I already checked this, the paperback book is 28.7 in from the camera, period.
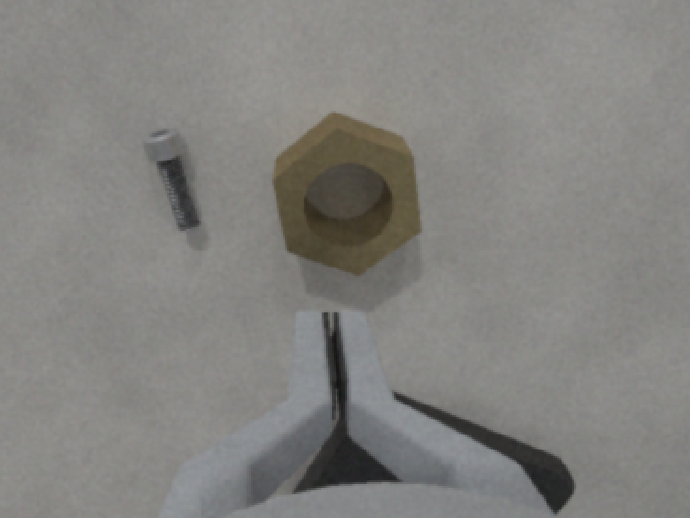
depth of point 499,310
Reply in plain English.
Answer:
Somewhere near 6.8 in.
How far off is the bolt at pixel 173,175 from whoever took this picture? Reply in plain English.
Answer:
5.6 in, roughly.
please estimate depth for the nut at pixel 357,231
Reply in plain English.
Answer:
5.9 in or so.
